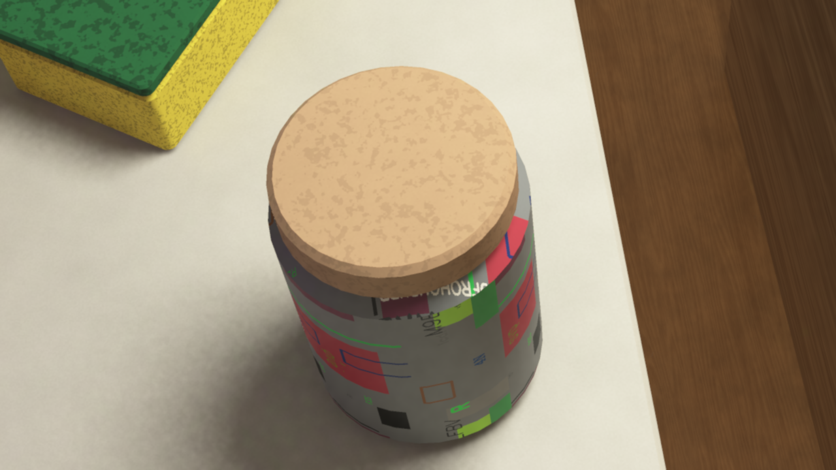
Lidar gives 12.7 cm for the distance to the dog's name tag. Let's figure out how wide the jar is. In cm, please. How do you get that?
Distance ≈ 43.8 cm
Opposite edges: (292, 297), (531, 210)
Apparent span = √((531 - 292)² + (297 - 210)²) = 254 px
Focal length ≈ 1590 px
Actual span = distance × apparent span / focal length = 43.8 × 254 / 1590 = 7.0 cm
